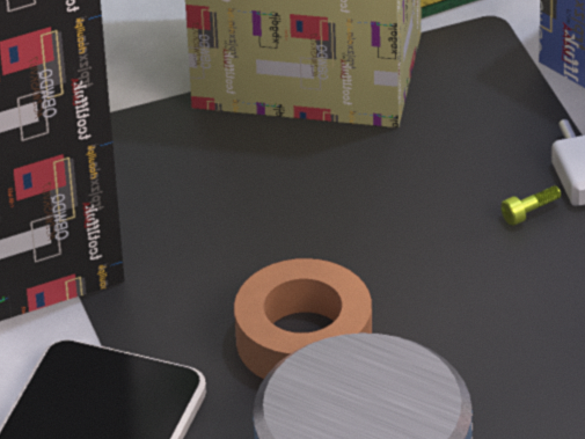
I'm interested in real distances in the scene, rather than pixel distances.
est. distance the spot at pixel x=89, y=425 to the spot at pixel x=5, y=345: 0.2 ft
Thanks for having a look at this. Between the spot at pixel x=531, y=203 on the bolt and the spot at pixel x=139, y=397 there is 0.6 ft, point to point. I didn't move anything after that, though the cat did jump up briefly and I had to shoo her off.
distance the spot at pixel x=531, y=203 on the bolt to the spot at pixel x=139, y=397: 0.6 ft
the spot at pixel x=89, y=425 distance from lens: 4.3 ft
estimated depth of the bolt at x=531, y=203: 4.5 ft
